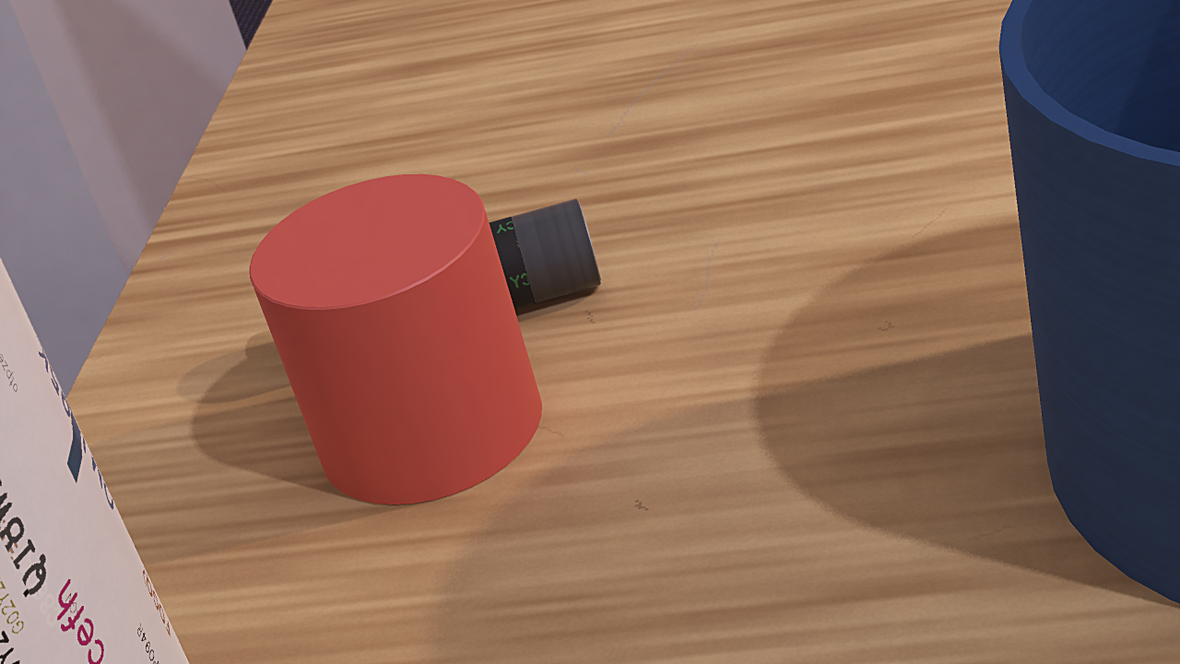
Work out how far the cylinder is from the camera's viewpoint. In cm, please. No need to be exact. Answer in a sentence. The cylinder sits 33 cm from the camera.
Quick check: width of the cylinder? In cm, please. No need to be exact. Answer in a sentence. The width across the cylinder works out to 4 cm.
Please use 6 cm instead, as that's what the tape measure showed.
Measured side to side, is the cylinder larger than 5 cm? Yes.
